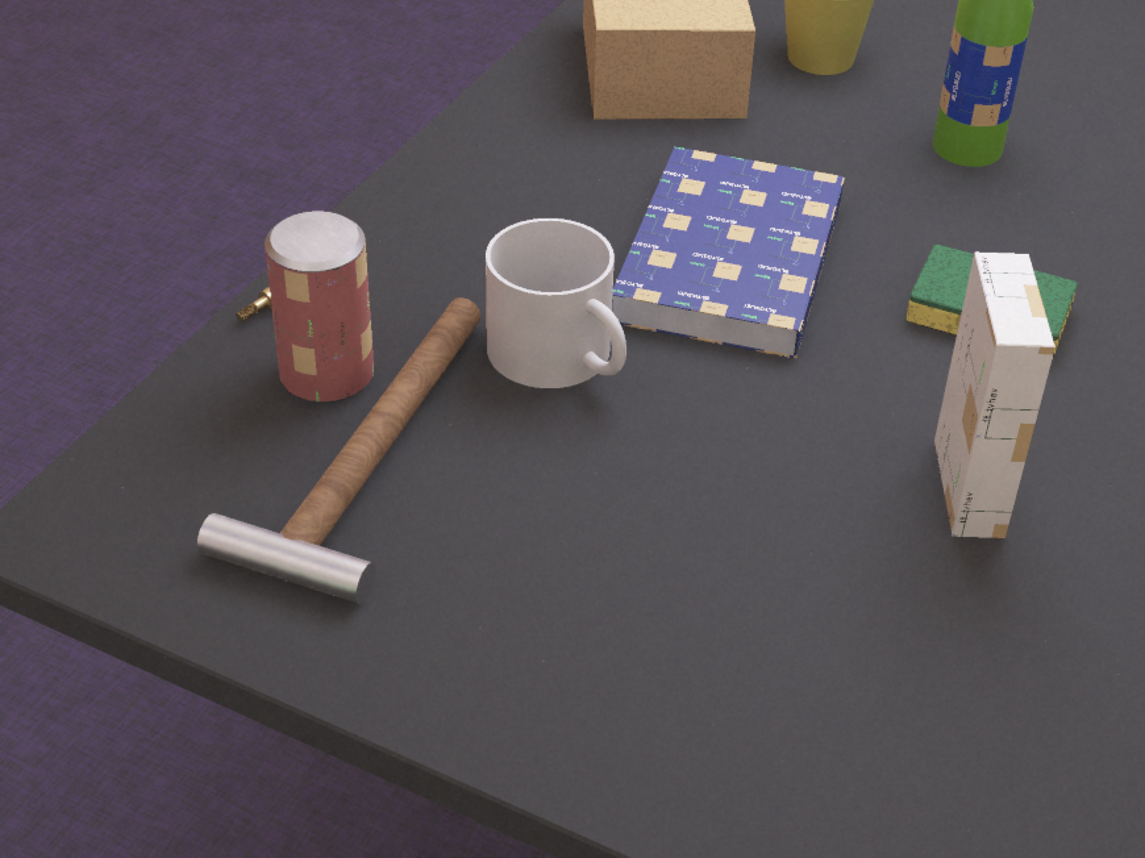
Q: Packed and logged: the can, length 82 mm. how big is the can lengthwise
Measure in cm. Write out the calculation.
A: True size = 8.2 cm (from the question)
No estimate is needed, so the answer is 8.2 cm.
